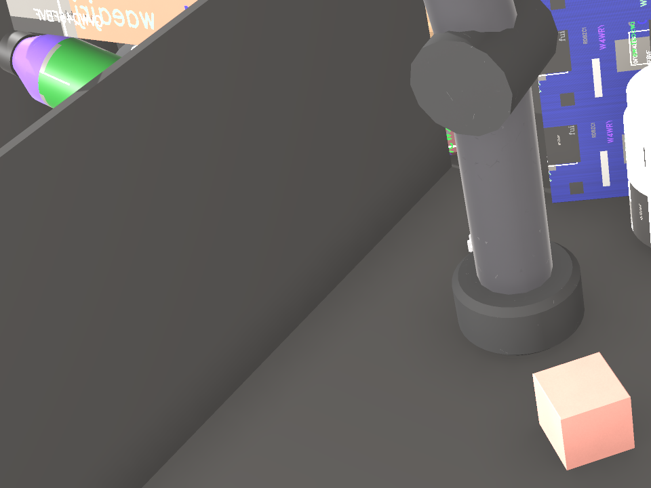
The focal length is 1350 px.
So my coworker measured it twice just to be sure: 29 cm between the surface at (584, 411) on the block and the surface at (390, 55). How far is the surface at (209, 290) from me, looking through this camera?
79 cm.
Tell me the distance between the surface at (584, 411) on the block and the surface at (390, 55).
29 cm.
